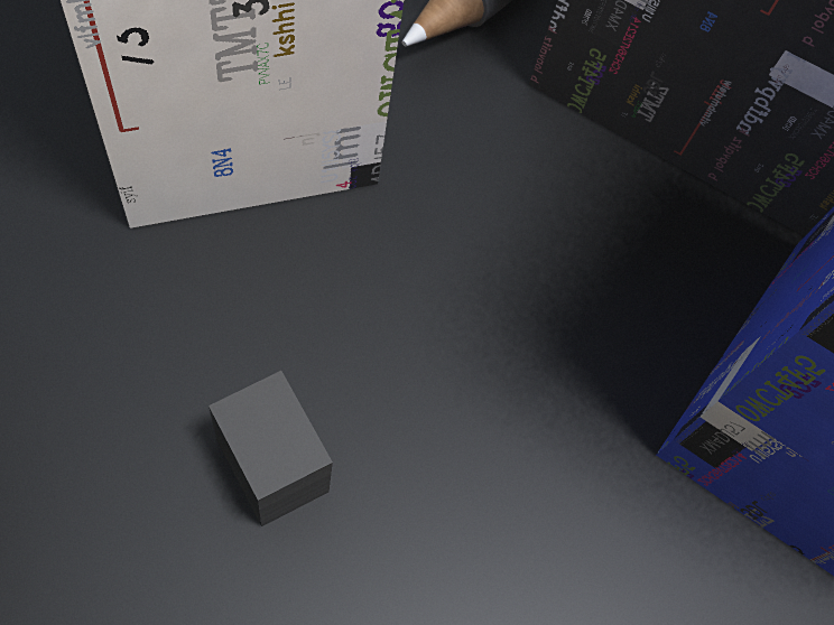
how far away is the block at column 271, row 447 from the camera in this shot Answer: 228 millimeters.
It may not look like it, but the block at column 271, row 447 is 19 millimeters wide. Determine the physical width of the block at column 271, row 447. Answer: 19 millimeters.
